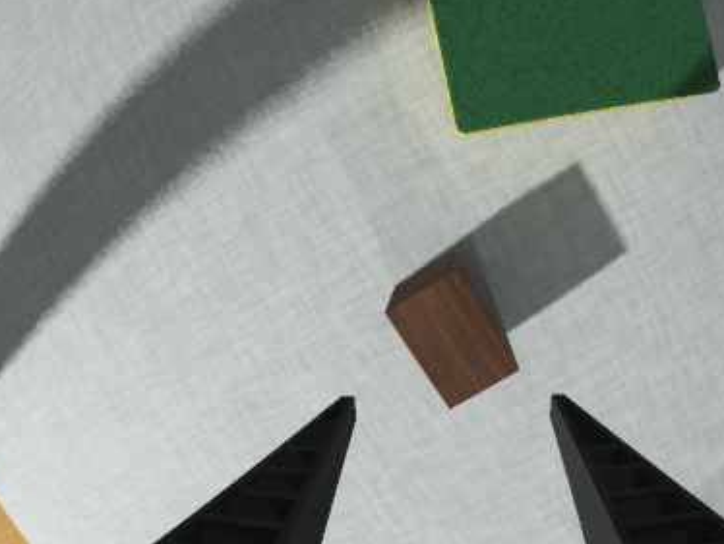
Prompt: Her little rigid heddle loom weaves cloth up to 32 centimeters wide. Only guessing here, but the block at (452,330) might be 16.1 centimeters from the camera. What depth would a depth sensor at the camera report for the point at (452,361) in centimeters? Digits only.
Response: 20.1

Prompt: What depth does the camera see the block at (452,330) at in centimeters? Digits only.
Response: 19.8

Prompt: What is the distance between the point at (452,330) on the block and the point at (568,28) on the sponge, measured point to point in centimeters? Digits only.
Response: 12.4

